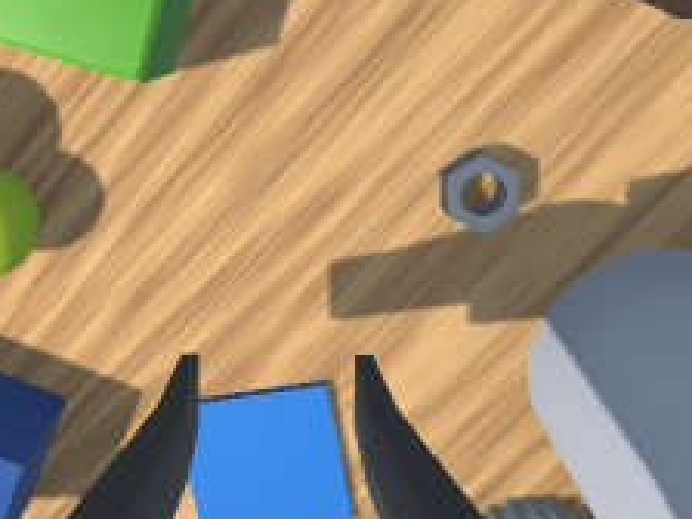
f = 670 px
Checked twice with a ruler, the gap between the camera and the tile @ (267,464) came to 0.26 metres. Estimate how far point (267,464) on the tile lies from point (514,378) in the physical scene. About 0.09 metres
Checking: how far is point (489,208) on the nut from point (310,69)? About 0.07 metres
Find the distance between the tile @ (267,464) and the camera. 0.26 metres
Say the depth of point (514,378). About 0.26 metres
